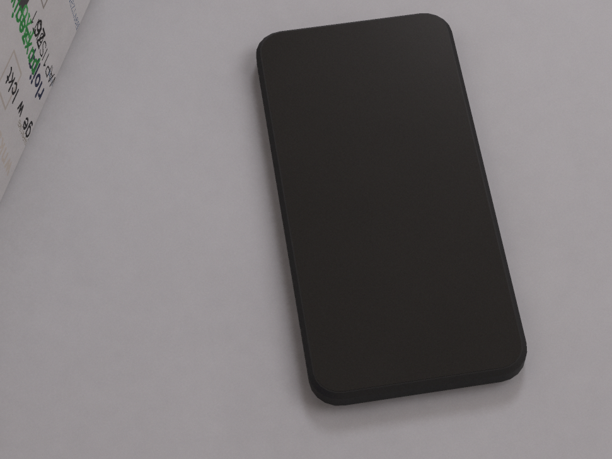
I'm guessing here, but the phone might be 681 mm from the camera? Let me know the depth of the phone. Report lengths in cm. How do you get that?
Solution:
Actual span ≈ 7.2 cm
Endpoints: (283, 224), (489, 190)
Span in pixels = √((489 − 283)² + (224 − 190)²) = 209 px
Focal length ≈ 1590 px
Distance from the camera = focal length × actual span ÷ span in pixels = 1590 × 7.2 ÷ 209 = 54.8 cm
